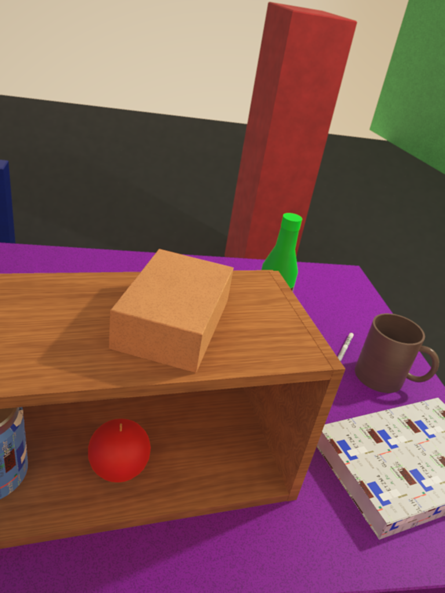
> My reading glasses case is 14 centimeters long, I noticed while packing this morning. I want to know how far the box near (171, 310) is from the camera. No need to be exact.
approx. 47 centimeters
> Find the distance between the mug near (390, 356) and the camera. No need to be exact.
approx. 78 centimeters
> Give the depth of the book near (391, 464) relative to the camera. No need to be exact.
approx. 66 centimeters
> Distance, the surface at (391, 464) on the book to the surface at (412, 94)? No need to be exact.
approx. 506 centimeters
